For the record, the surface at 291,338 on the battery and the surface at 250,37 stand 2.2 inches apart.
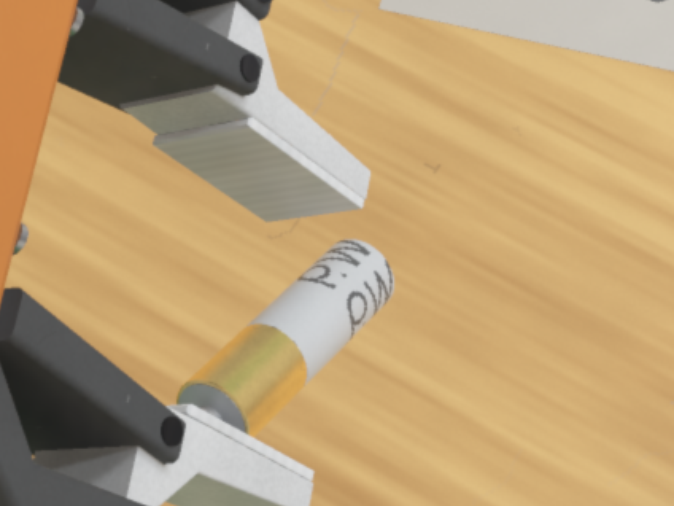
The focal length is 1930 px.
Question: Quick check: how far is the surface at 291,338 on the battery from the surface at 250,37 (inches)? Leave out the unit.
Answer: 2.2

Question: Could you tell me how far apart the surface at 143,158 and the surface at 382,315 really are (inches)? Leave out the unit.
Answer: 3

